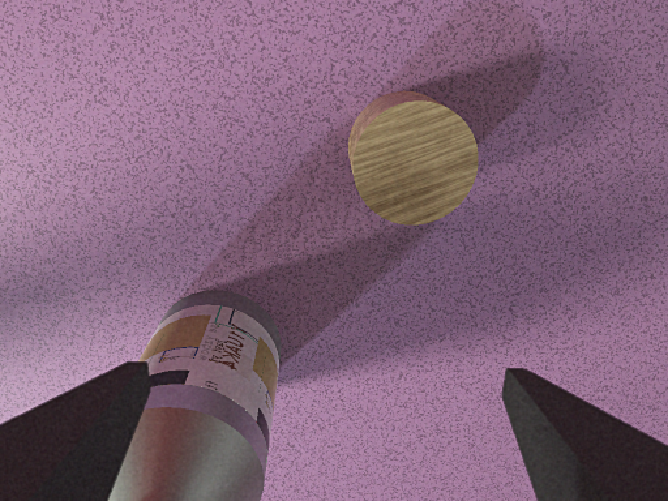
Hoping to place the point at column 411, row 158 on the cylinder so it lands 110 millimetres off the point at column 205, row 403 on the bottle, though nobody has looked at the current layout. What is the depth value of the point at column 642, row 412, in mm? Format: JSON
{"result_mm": 284}
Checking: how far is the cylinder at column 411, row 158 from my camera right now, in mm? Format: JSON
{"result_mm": 195}
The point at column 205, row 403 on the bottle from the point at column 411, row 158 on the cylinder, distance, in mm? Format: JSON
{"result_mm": 111}
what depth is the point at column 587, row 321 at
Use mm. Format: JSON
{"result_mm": 263}
